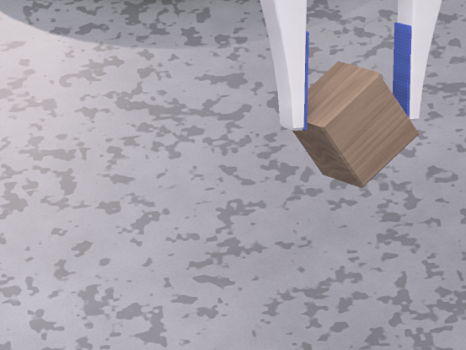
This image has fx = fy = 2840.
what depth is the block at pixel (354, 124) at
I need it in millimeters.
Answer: It's roughly 916 millimeters from the lens.
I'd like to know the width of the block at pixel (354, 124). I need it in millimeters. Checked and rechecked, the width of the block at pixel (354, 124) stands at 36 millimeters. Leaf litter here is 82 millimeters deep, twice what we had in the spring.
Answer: Using the given value, 36 millimeters.
